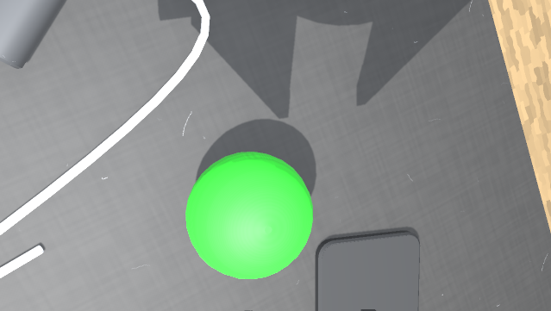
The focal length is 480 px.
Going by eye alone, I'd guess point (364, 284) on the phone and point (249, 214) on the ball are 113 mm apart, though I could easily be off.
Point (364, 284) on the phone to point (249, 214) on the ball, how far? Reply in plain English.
It comes to 126 mm.
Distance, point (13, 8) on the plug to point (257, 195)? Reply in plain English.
It comes to 136 mm.
